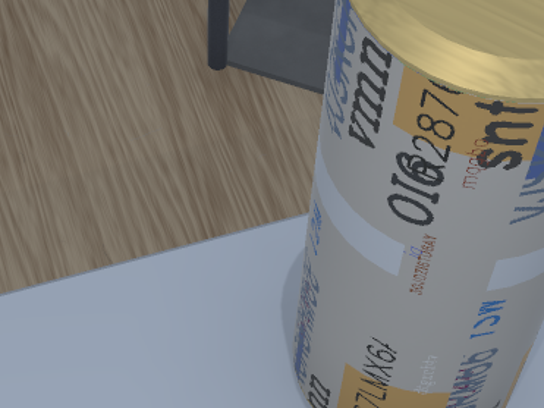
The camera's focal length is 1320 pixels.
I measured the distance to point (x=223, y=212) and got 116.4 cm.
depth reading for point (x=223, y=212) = 116.4 cm
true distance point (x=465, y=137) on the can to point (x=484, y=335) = 6.2 cm
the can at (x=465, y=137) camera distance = 20.1 cm
